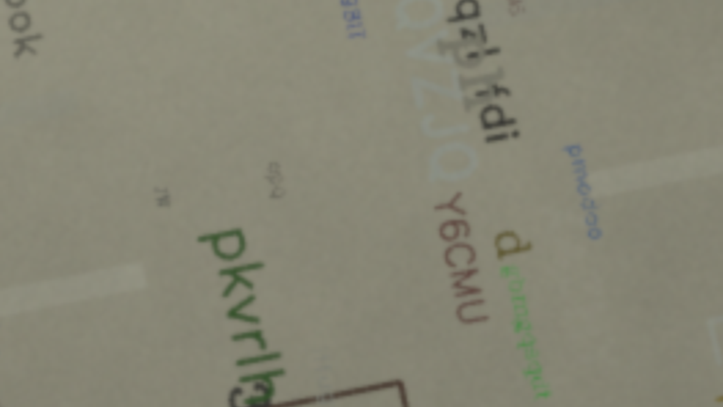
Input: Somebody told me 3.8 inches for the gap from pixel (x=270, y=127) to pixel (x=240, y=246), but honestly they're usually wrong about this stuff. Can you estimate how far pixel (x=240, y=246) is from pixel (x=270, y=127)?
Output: About 0.6 inches.
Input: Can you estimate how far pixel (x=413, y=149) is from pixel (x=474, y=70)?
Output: About 0.5 inches.
